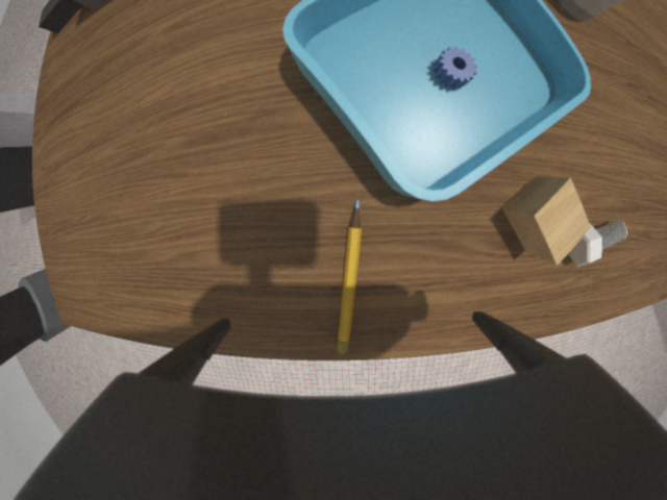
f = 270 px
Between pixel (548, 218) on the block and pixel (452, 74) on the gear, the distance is 3.5 in.
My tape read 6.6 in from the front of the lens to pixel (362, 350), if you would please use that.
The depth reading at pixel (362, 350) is 6.6 in.
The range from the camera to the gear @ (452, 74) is 4.3 in.
